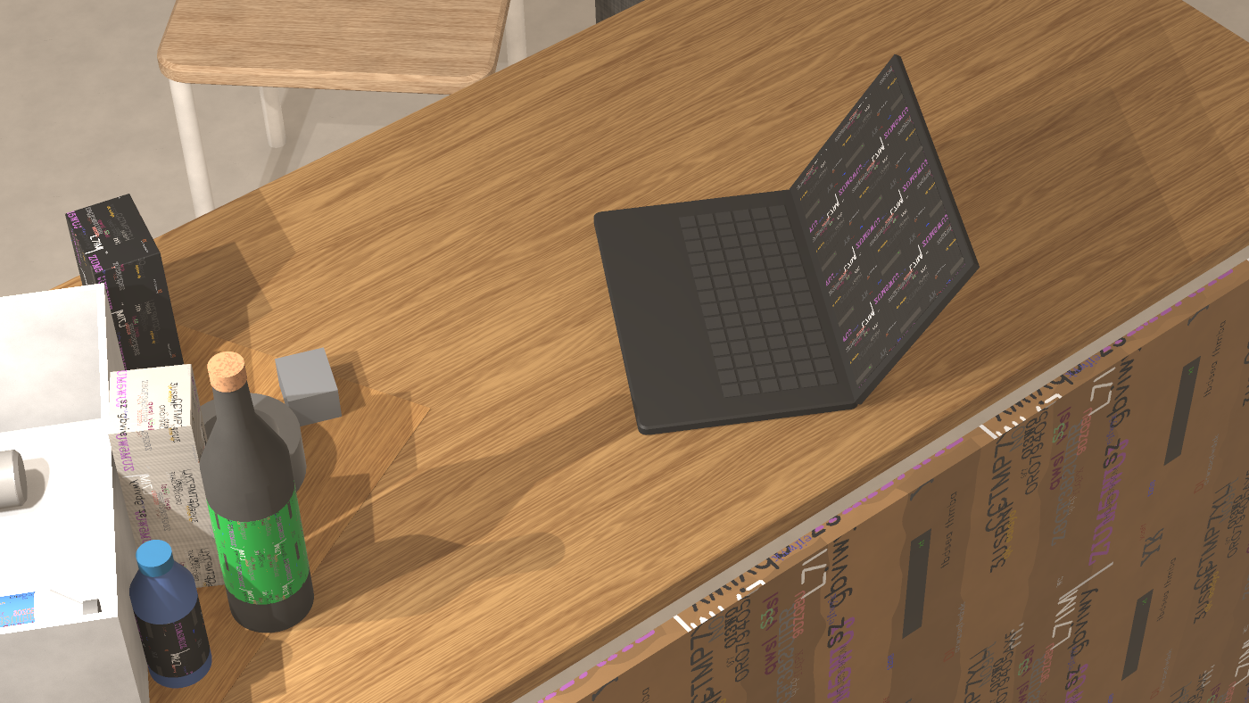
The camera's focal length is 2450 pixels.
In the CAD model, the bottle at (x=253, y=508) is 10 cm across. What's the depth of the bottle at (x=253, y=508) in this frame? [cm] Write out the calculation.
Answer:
Physical span ≈ 10.0 cm (given)
Edge pixels: (207, 500), (293, 483)
Apparent span = √((293 - 207)² + (500 - 483)²) = 88 px
Distance = focal length × physical span / apparent span = 2450 × 10.0 / 88 = 278.4 cm
